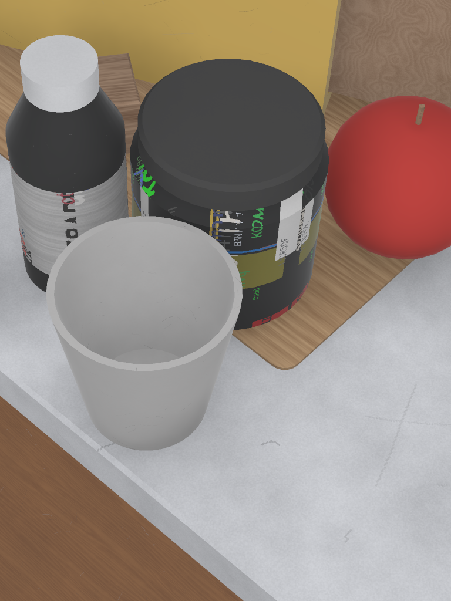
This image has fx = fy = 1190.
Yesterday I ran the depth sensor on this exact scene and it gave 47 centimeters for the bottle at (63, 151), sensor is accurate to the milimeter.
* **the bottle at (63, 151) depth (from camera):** 47 centimeters.
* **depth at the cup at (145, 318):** 51 centimeters.
